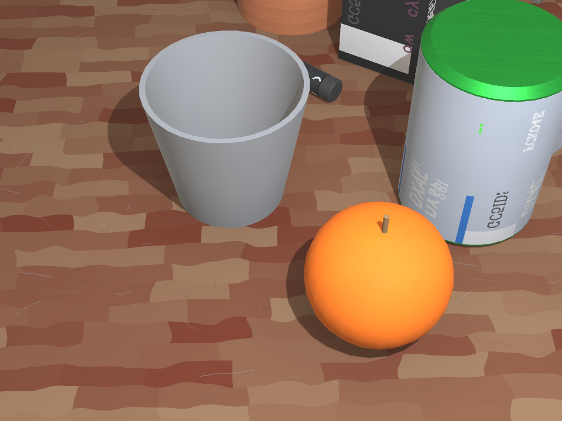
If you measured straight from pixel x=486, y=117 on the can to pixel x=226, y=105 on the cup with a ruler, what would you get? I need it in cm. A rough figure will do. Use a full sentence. The direct distance between pixel x=486, y=117 on the can and pixel x=226, y=105 on the cup works out to 16 centimeters.
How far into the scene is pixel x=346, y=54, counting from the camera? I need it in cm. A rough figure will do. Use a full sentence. The depth of pixel x=346, y=54 is 55 centimeters.
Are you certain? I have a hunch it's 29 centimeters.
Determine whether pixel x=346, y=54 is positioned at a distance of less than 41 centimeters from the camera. nope
